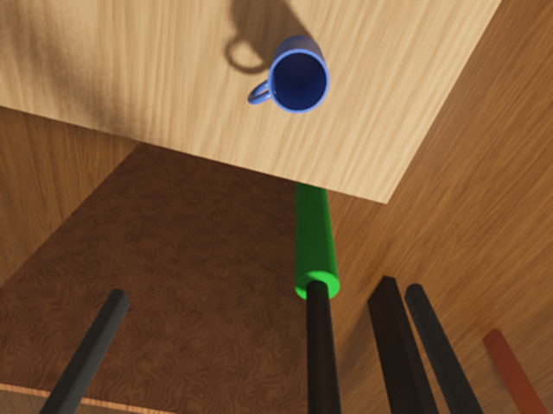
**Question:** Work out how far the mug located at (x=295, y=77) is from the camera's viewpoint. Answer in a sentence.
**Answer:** I'd estimate 44.4 cm.

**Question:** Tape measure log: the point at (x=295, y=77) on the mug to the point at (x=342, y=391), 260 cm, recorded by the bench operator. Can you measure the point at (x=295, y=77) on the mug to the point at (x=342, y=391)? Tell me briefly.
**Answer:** According to the information above, 260 cm.

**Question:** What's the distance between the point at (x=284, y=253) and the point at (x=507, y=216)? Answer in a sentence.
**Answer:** It comes to 117.2 cm.

